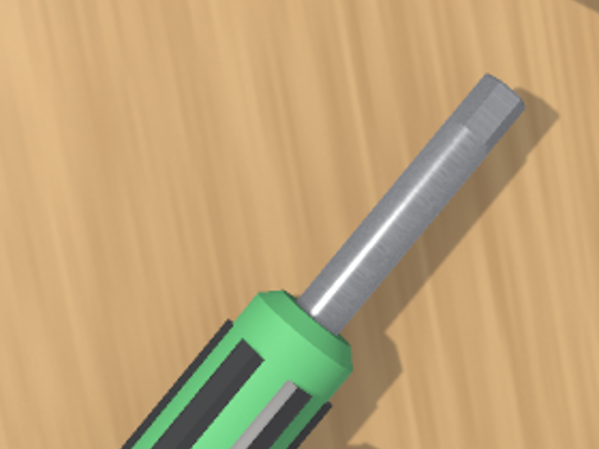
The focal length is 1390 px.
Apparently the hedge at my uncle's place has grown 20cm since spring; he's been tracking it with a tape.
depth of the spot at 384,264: 23.6cm.
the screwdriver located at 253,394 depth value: 23cm.
